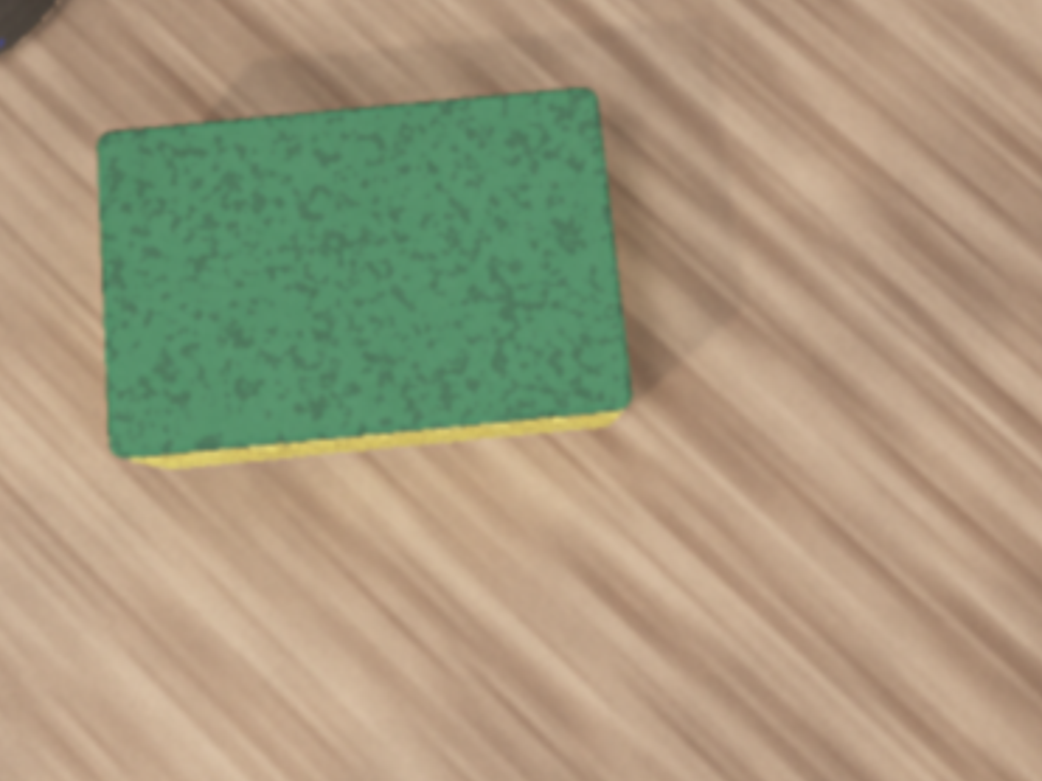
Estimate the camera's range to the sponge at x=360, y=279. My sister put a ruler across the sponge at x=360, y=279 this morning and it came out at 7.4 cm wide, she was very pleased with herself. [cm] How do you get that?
True size ≈ 7.4 cm (as stated)
Edge pixels: (341, 111), (373, 447)
Size in the image = sqrt((373 - 341)^2 + (447 - 111)^2) = 338 px
Focal length ≈ 1320 px
Depth = focal length * true size / size in the image = 1320 * 7.4 / 338 = 28.9 cm
